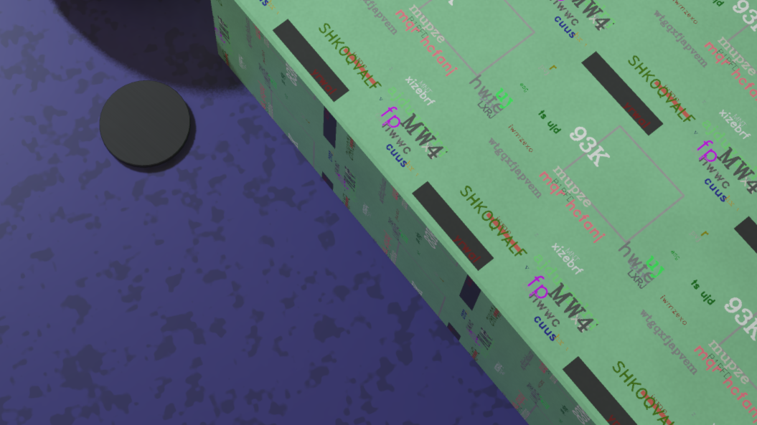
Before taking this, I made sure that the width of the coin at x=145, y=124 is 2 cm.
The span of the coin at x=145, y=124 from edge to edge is 2 cm.
